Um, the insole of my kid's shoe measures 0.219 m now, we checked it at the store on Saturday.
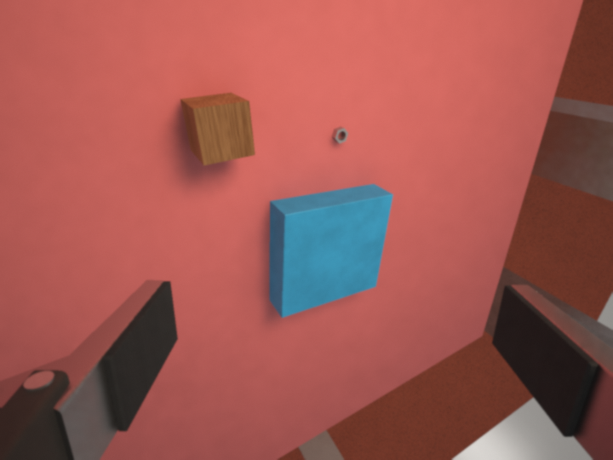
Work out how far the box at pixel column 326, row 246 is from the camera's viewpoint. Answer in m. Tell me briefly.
I'd say 0.438 m.

